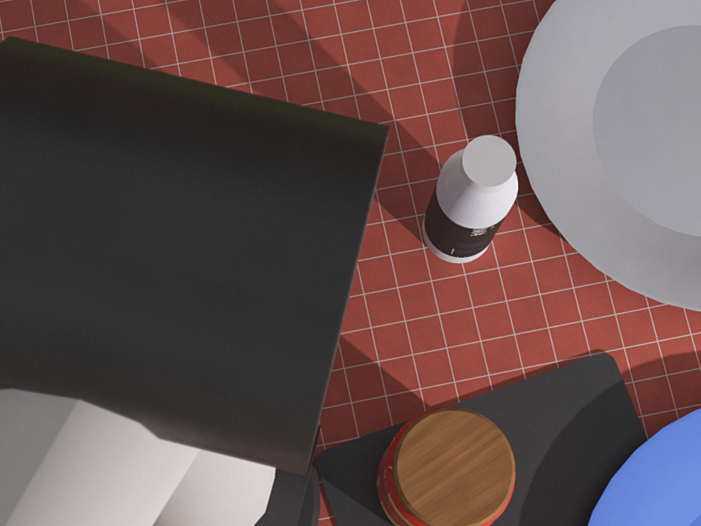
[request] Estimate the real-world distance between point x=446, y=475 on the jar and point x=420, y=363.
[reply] approx. 0.132 m
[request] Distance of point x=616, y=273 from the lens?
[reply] approx. 0.892 m
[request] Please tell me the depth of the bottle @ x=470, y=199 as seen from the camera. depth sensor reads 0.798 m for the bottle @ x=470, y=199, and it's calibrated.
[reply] 0.798 m
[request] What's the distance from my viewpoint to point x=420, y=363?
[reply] approx. 0.895 m
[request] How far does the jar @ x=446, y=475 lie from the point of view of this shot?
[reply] approx. 0.775 m
